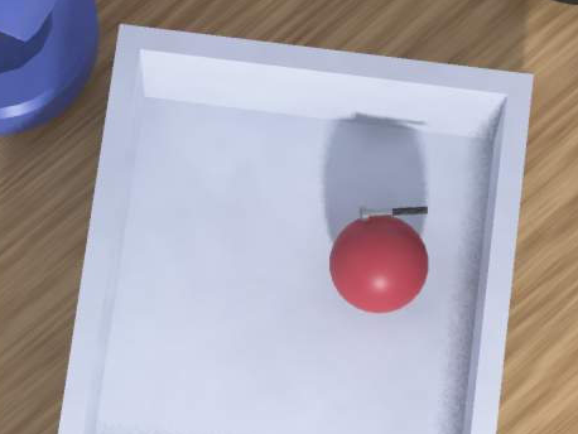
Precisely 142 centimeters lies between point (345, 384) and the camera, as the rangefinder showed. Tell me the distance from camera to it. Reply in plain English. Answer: Point (345, 384) has a depth from the camera of 142 centimeters.
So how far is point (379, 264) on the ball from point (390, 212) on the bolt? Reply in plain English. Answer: Taking depth into account, point (379, 264) on the ball and point (390, 212) on the bolt are 3 centimeters apart.
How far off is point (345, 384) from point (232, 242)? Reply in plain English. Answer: The vector from point (232, 242) to point (345, 384) has a length of 9 centimeters.
